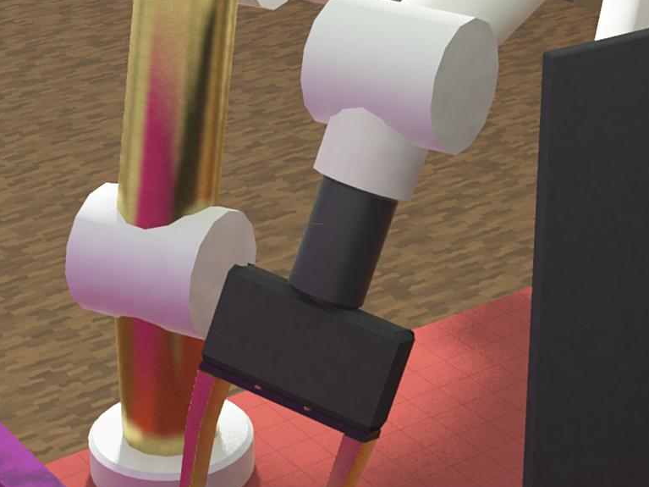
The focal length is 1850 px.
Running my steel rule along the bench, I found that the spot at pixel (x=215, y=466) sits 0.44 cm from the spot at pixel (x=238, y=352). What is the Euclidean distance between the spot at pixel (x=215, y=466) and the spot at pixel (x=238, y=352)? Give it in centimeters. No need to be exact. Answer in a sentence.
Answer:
About 25 cm, going by the photo. Is 0.44 cm a typo?
